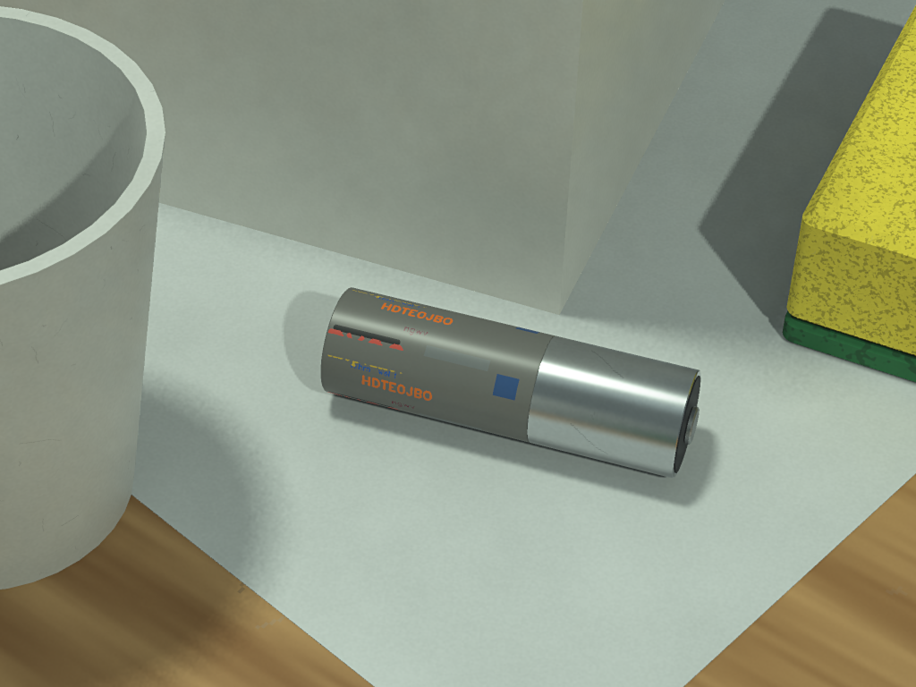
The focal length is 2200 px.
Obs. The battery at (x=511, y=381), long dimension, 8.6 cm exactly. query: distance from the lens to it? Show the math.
True size = 8.6 cm (given)
Edge pixels: (325, 335), (695, 426)
Apparent size = sqrt((695 - 325)^2 + (426 - 335)^2) = 381 px
Depth = focal length * true size / apparent size = 2200 * 8.6 / 381 = 49.7 cm
